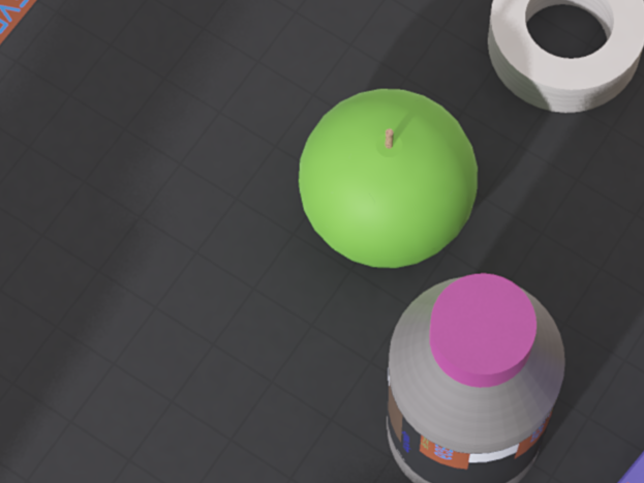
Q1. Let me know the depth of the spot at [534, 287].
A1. 63.6 cm.

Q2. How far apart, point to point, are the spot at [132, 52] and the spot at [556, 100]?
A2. 15.5 cm.

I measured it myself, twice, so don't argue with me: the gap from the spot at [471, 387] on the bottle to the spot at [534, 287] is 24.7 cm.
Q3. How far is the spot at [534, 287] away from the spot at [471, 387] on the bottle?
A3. 24.7 cm.

